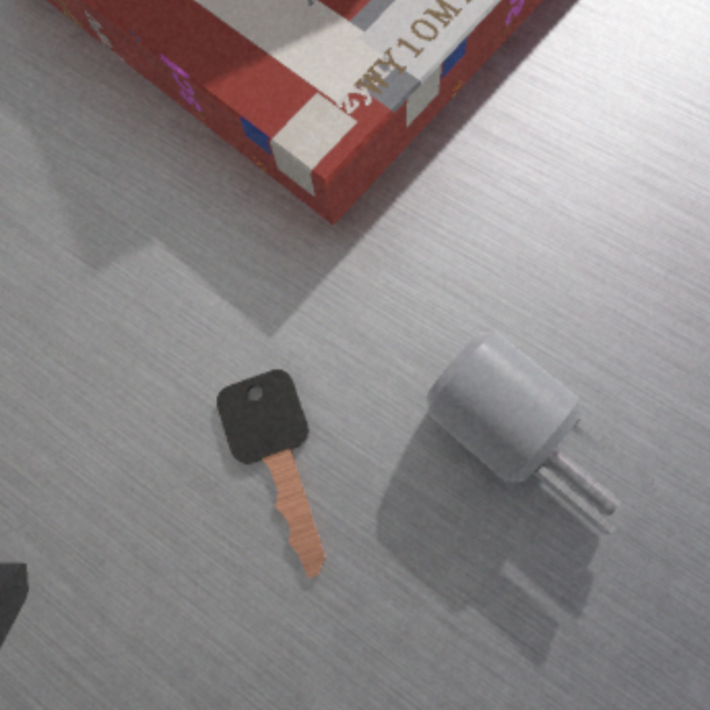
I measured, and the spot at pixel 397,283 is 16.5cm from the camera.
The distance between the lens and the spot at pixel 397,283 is 16.5cm.
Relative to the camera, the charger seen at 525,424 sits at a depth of 13.5cm.
